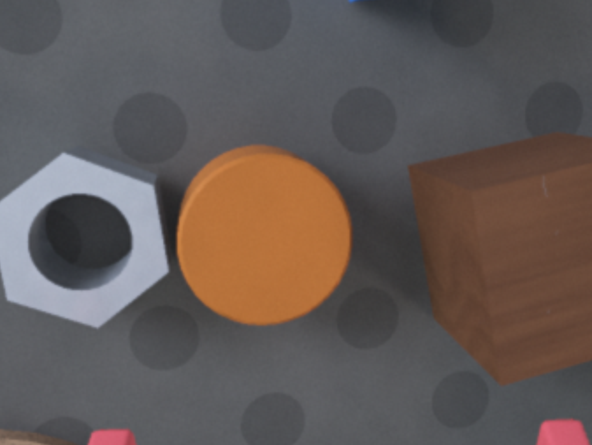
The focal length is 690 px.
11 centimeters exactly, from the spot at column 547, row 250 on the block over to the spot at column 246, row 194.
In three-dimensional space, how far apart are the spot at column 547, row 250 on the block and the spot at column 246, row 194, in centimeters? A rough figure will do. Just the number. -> 11
